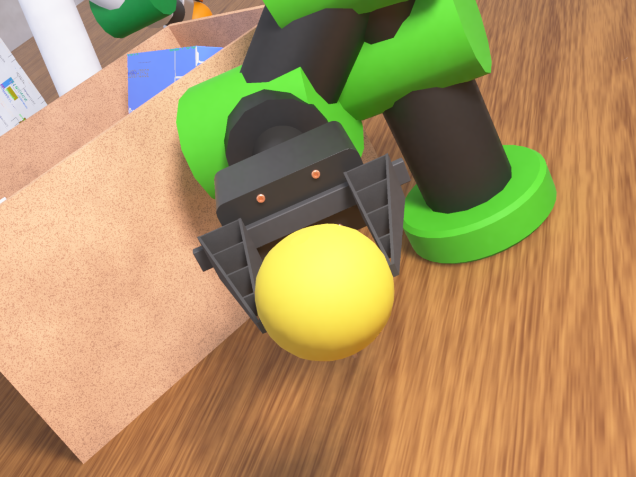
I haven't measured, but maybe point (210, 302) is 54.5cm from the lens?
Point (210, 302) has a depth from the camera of 70.6cm.
